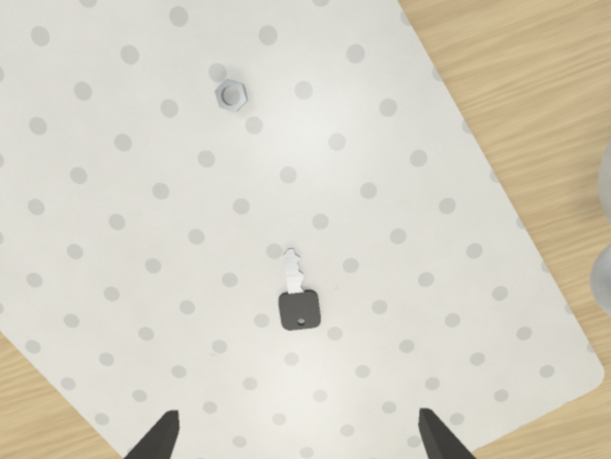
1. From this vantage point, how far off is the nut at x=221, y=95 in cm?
20.9cm
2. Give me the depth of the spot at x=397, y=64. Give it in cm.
20.9cm
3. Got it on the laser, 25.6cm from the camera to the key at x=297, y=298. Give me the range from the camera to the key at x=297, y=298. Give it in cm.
25.6cm
